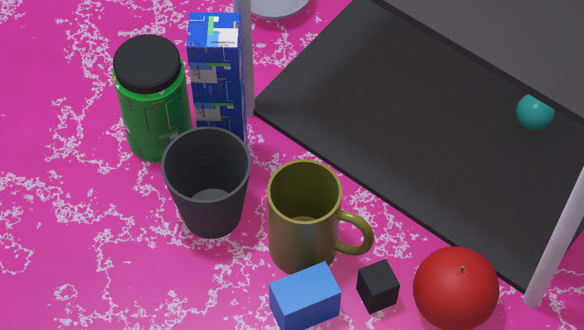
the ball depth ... 108.7 centimeters
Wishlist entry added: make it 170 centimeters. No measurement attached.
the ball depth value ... 108.7 centimeters
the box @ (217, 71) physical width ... 4.8 centimeters
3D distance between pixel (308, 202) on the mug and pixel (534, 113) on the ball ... 25.7 centimeters
